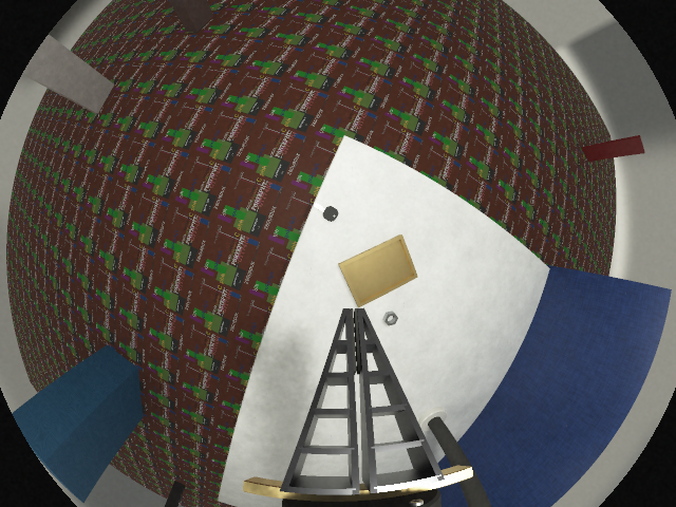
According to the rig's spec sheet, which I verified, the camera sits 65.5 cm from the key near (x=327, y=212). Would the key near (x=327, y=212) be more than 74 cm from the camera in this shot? No
